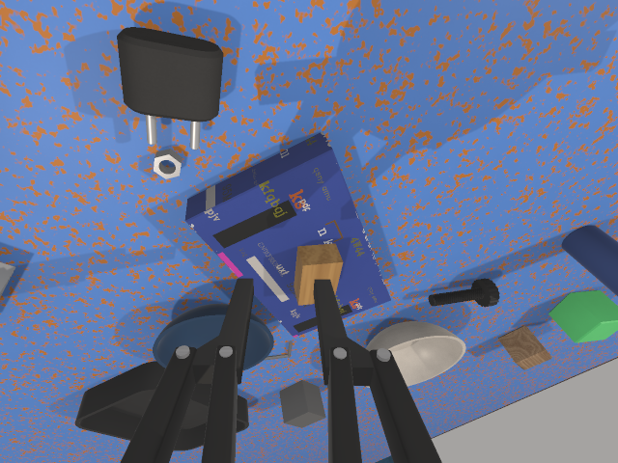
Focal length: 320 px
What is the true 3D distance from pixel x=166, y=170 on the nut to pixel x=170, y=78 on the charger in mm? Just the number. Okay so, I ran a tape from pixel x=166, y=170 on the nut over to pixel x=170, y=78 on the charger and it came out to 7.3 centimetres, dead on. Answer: 73
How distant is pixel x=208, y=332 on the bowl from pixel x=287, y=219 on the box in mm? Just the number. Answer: 187
